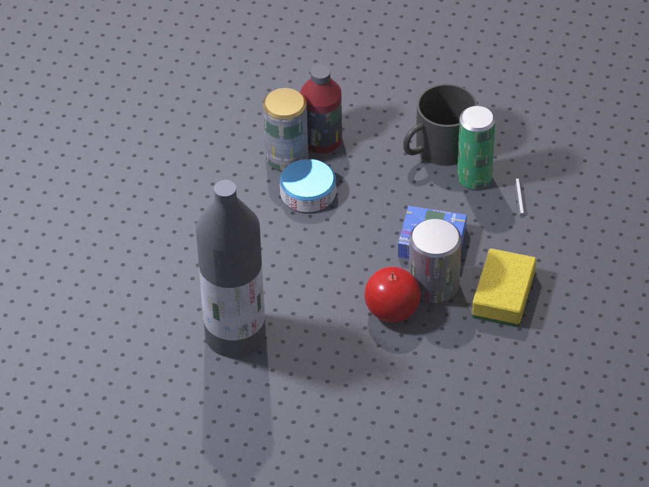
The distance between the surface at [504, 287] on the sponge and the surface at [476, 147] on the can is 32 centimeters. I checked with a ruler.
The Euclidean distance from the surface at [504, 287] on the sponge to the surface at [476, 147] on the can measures 32 centimeters.
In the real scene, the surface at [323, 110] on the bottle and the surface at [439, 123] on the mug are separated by 29 centimeters, point to point.
